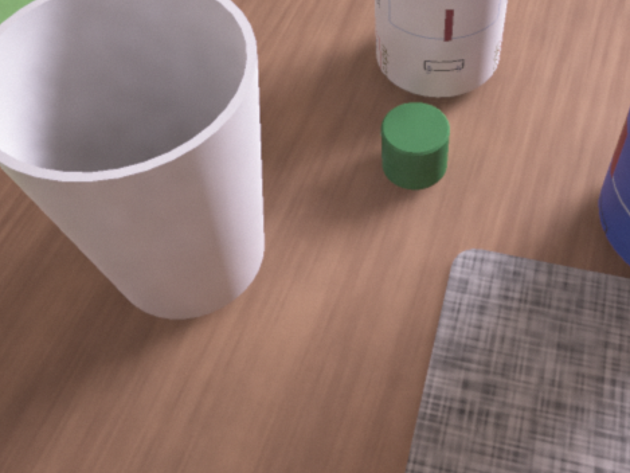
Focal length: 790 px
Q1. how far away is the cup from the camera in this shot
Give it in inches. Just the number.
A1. 11.7

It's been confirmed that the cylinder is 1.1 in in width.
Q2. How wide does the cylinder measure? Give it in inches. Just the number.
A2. 1.1

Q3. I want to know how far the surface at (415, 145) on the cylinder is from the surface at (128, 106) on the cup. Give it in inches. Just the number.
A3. 4.6

